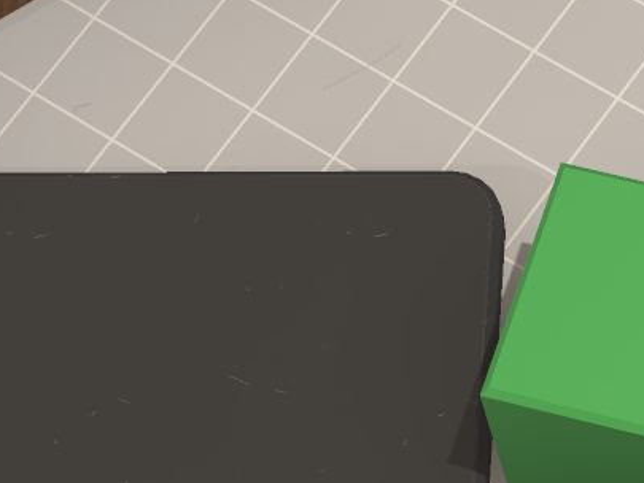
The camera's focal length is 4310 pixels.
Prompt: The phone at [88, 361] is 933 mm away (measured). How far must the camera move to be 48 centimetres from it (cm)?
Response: 45.3

